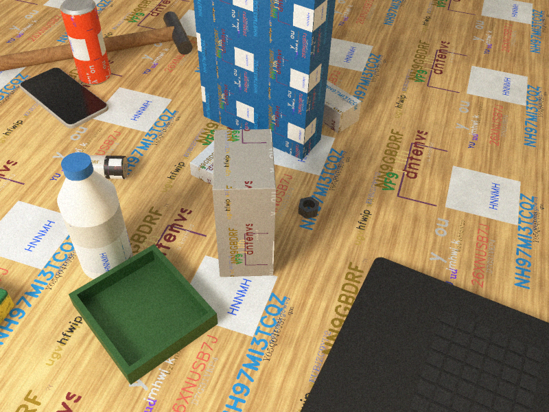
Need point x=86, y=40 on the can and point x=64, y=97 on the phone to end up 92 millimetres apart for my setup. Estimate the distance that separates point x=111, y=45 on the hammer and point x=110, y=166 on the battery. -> 327 millimetres
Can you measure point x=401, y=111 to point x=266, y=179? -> 414 millimetres
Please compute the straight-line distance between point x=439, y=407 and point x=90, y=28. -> 726 millimetres
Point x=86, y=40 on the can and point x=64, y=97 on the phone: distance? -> 99 millimetres
